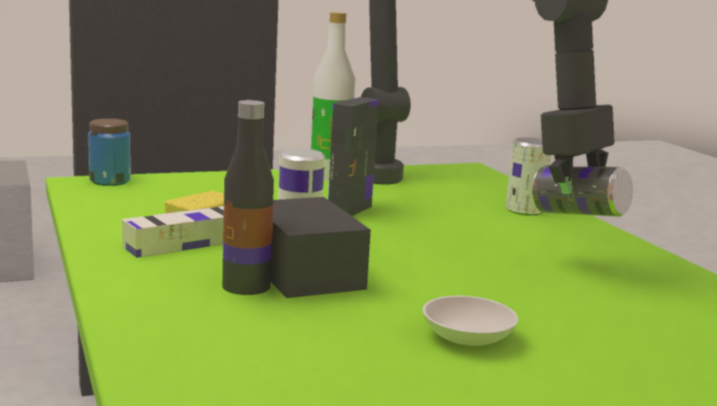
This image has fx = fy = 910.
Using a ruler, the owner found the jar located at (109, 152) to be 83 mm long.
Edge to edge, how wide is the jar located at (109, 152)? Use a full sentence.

The width across the jar located at (109, 152) works out to 49 mm.

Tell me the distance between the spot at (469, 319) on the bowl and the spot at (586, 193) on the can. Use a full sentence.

A string stretched from the spot at (469, 319) on the bowl to the spot at (586, 193) on the can would measure 197 mm.

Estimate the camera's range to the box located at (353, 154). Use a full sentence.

The z-distance from the camera to the box located at (353, 154) is 1040 mm.

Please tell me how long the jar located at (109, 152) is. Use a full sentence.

Along its longest axis, the jar located at (109, 152) measures 83 mm.

